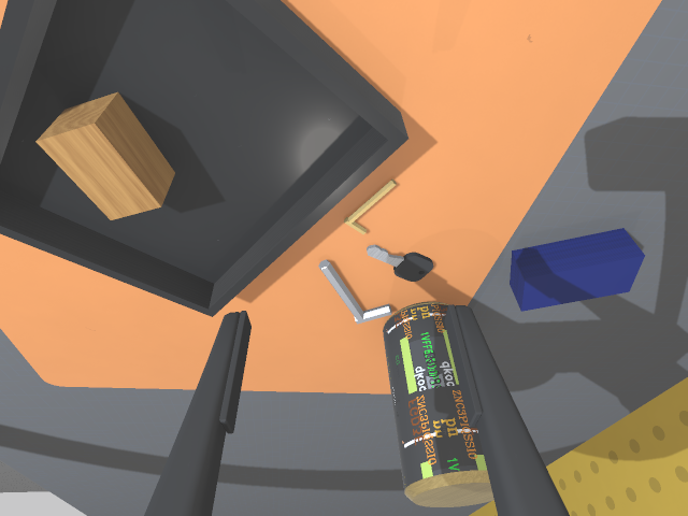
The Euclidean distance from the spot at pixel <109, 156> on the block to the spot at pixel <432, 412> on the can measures 22 centimeters.
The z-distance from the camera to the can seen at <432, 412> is 24 centimeters.
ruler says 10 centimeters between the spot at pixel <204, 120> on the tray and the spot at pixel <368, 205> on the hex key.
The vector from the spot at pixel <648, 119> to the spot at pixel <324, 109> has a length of 17 centimeters.
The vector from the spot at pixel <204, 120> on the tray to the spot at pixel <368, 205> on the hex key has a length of 10 centimeters.
